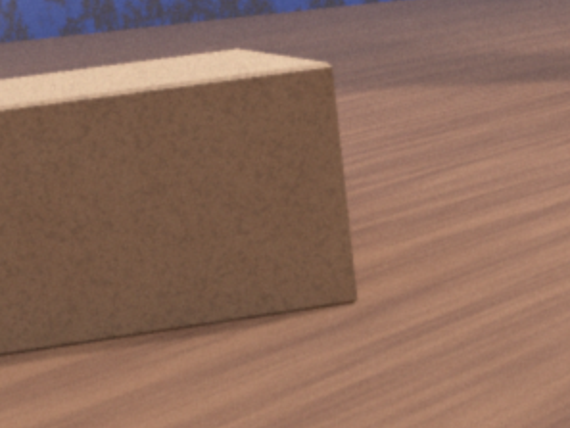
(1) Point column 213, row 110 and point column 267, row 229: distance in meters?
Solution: 0.025
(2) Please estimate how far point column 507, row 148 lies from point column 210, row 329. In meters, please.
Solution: 0.208
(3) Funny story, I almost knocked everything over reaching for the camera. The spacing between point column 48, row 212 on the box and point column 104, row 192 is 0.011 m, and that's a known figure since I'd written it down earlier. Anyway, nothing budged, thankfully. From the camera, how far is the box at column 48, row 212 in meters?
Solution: 0.228
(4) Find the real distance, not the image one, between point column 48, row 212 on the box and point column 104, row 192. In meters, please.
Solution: 0.011
